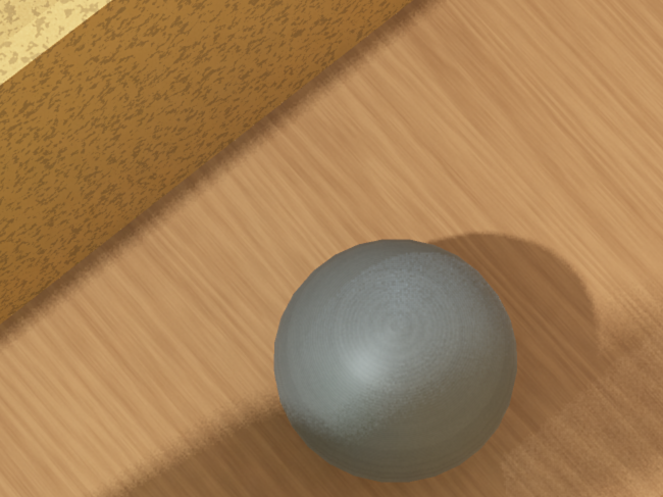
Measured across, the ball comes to 5.5 centimeters.
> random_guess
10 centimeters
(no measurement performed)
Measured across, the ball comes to 5.5 centimeters.
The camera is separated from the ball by 54.2 centimeters.
